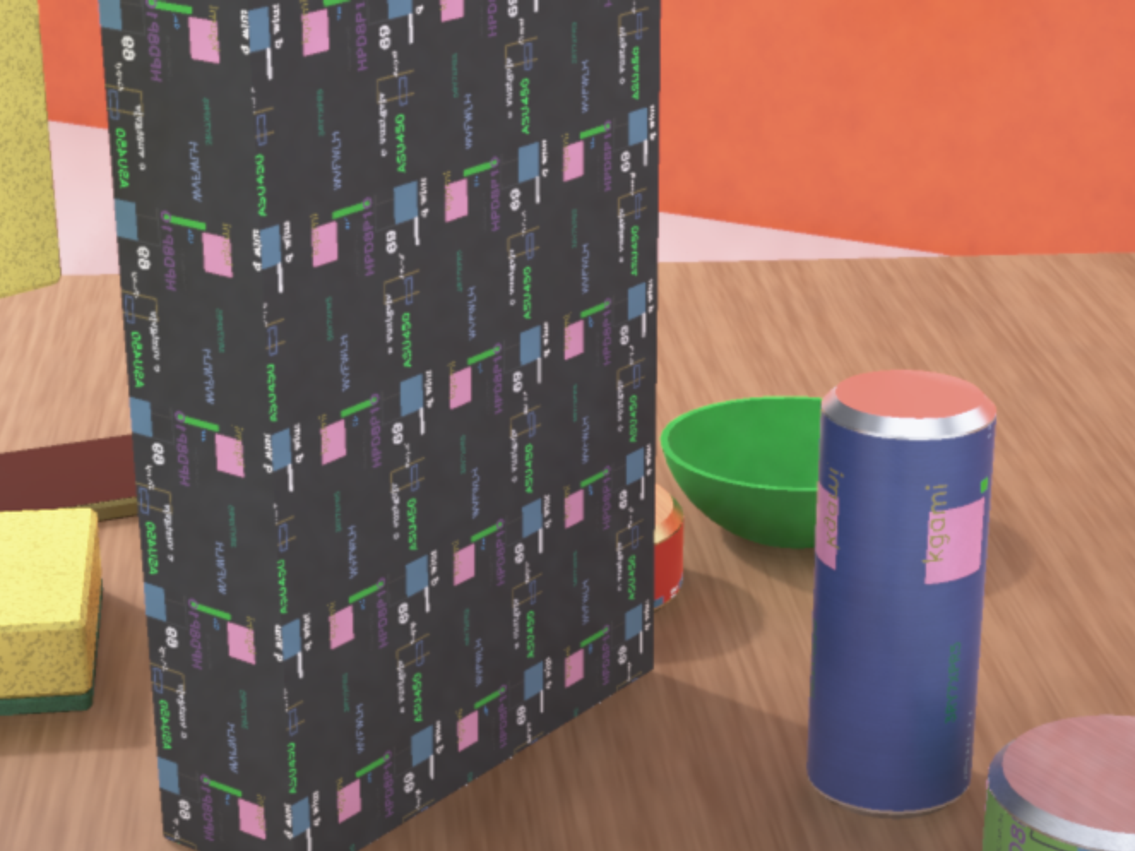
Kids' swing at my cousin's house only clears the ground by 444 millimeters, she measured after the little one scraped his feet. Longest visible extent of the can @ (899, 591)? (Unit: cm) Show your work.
Depth: about 78.8 cm
Edges: (892, 818), (910, 370)
Apparent size = sqrt((910 - 892)^2 + (818 - 370)^2) = 448 px
Focal length: about 2550 px
Real size = depth * apparent size / focal length = 78.8 * 448 / 2550 = 13.8 cm
